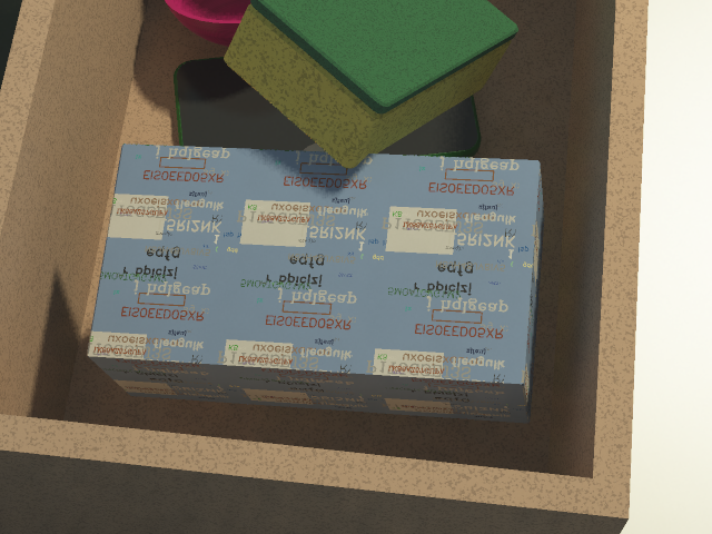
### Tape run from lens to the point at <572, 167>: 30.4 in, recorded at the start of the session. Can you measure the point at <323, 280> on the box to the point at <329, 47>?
3.7 in

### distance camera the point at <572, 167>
30.4 in

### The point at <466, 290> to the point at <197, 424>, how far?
7.4 in

